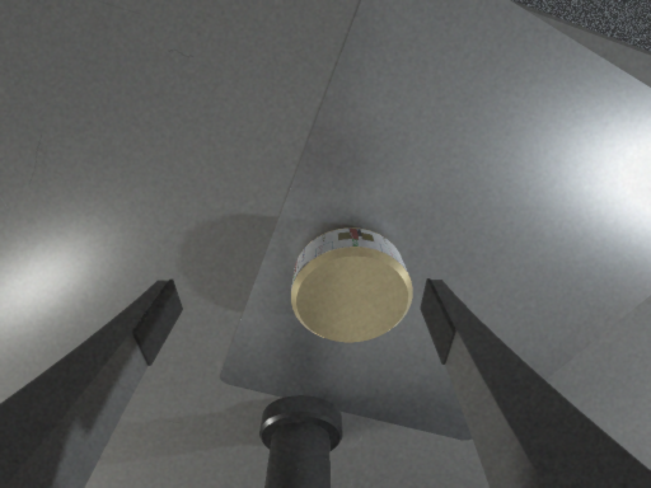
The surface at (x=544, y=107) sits 18 centimeters from the camera.
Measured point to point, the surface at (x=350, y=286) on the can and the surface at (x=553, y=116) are 16 centimeters apart.
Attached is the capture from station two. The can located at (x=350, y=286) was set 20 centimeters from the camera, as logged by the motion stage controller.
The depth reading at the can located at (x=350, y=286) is 20 centimeters.
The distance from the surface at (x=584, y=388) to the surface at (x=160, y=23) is 48 centimeters.
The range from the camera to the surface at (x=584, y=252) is 23 centimeters.
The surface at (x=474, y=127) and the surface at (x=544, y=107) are 4 centimeters apart.
